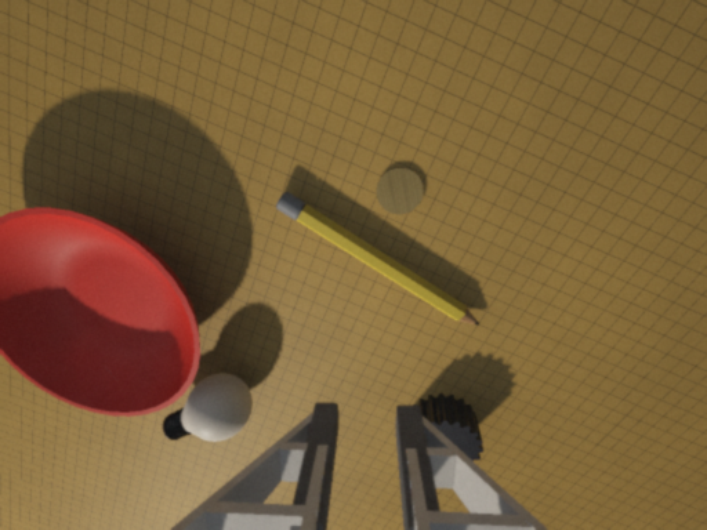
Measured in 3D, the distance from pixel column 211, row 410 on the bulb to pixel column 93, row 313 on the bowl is 0.095 m.
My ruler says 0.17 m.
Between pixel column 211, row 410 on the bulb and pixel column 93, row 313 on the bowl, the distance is 0.17 m.
